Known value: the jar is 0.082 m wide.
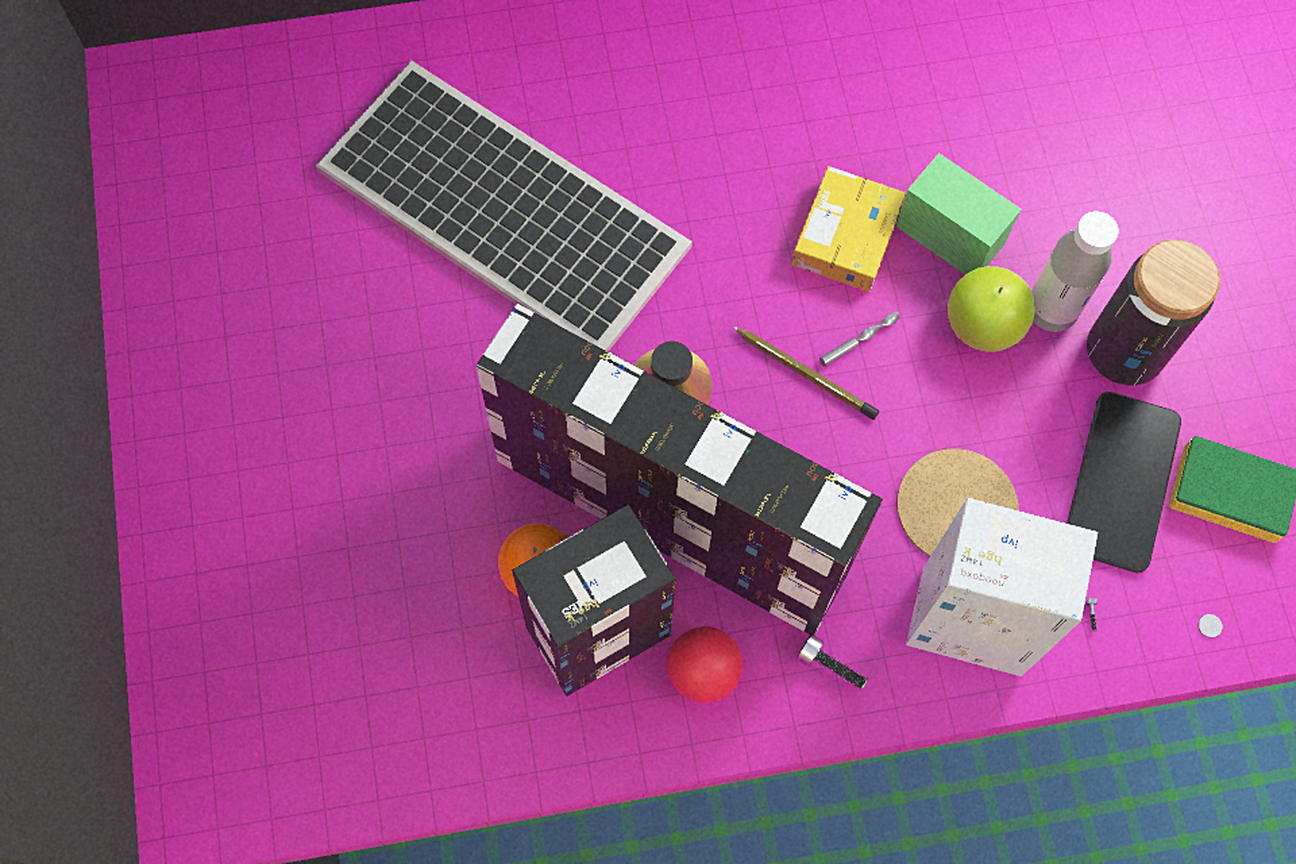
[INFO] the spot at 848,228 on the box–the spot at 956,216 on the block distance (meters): 0.114
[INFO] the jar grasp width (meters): 0.082
